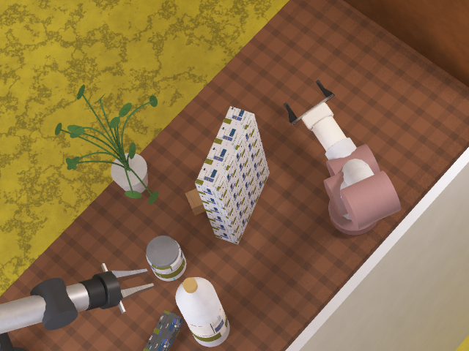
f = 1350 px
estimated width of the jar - 0.3 ft
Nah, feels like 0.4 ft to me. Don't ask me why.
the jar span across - 0.3 ft
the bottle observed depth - 9.5 ft
